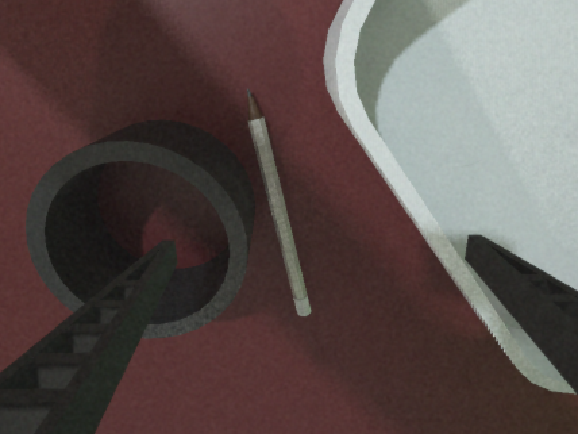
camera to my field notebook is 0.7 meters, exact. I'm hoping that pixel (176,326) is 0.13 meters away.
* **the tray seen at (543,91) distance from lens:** 0.18 meters
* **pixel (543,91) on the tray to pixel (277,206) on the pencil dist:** 0.14 meters
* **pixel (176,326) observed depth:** 0.17 meters
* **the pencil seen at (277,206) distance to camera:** 0.19 meters
